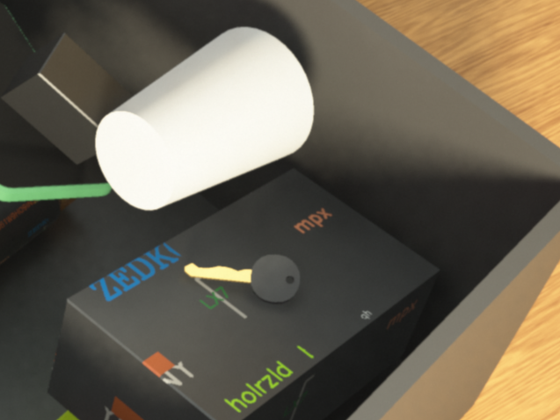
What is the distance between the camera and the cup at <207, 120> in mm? 588 mm
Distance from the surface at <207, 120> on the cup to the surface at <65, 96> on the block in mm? 66 mm
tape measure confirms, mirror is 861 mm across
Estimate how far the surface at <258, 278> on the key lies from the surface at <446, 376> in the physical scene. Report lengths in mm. 101 mm
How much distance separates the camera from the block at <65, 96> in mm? 601 mm
